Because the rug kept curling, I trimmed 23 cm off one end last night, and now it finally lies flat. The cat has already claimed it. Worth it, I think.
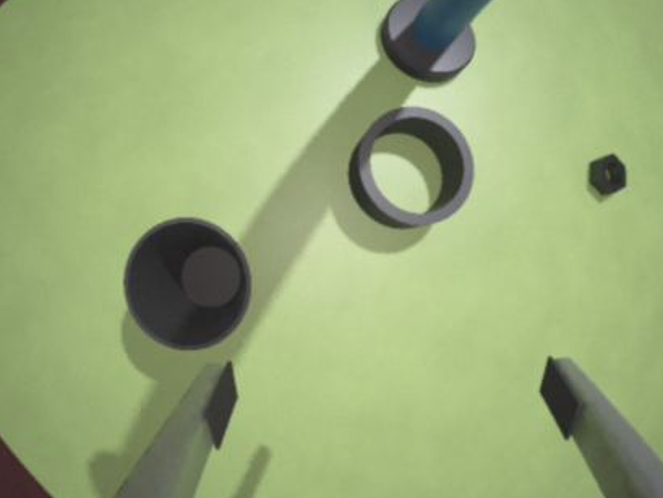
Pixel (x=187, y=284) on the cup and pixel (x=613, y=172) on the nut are 44 cm apart.
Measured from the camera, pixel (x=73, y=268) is 33 cm away.
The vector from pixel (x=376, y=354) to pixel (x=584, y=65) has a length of 39 cm.
